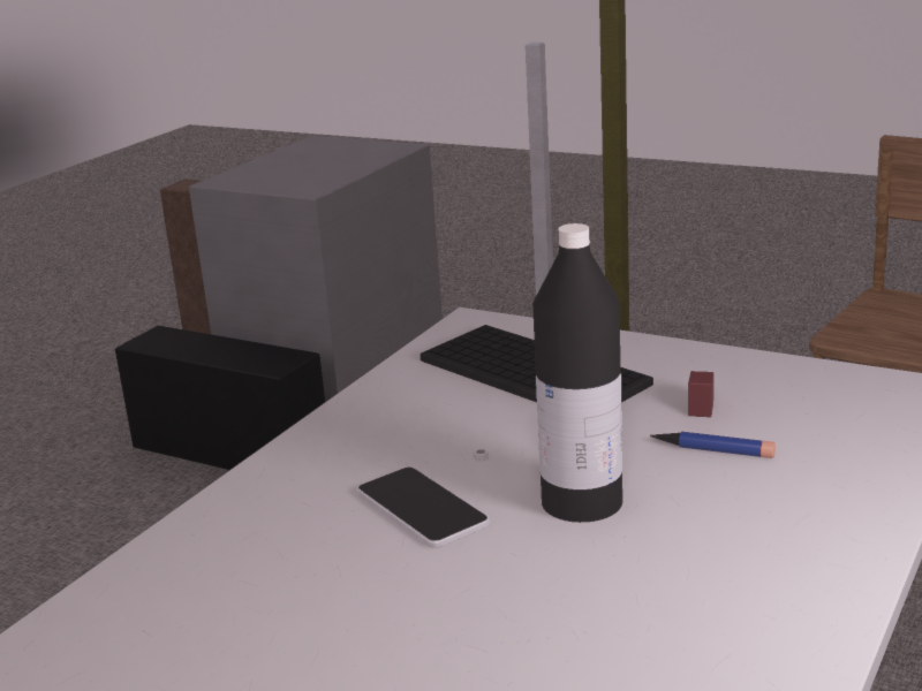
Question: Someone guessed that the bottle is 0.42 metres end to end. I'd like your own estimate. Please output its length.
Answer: 0.32 metres

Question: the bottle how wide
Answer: 0.09 metres

